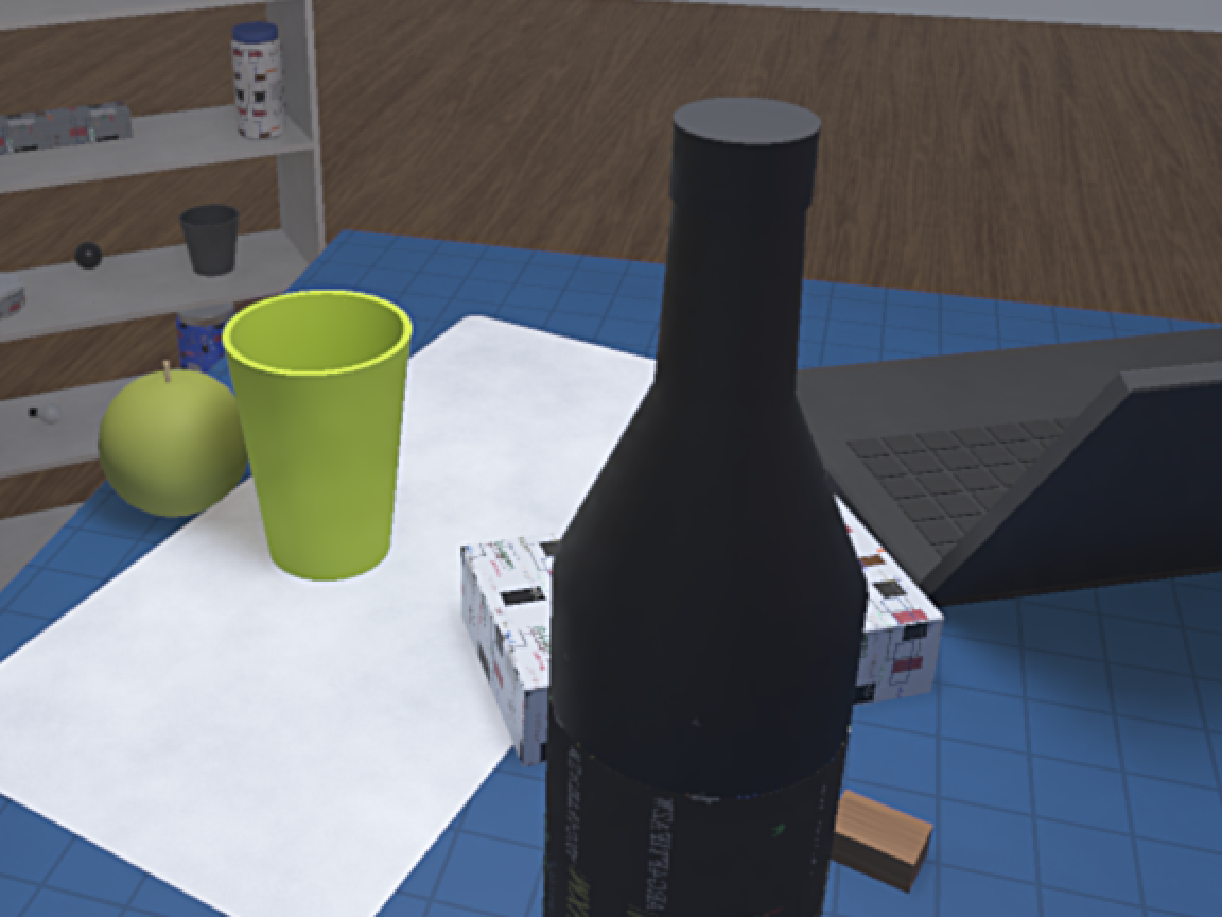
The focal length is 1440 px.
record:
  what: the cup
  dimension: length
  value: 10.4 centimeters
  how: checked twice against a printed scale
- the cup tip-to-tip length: 10.4 centimeters.
